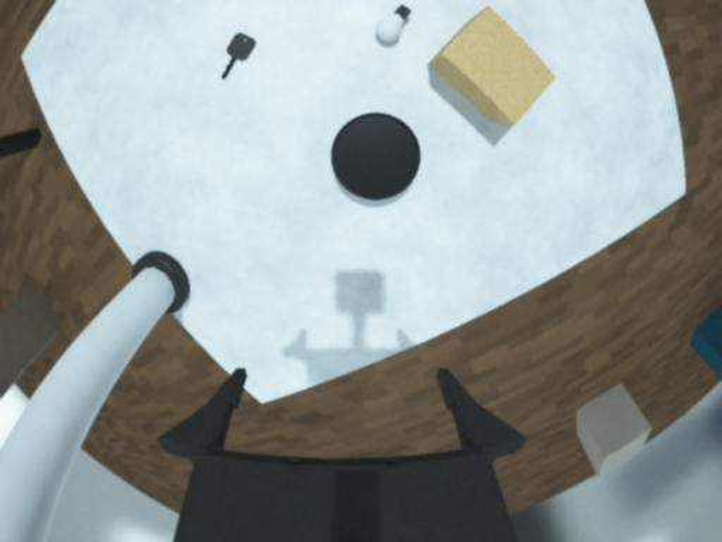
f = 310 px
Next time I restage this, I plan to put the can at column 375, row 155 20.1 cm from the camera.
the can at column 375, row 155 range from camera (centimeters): 27.4
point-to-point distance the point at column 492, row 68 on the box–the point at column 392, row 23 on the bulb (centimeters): 10
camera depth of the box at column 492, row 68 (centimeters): 21.2
